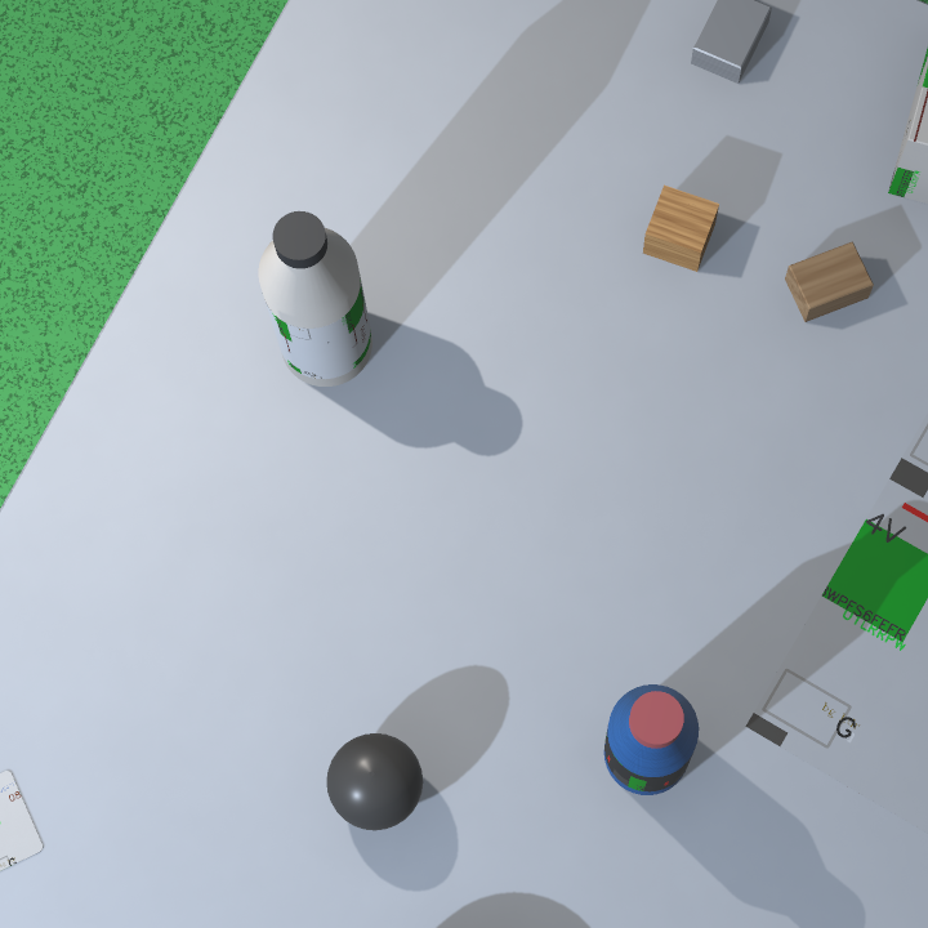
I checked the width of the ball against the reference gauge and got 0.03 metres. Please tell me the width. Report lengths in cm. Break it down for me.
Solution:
Real span ≈ 3.0 cm, as given
Answer: 3.0 cm
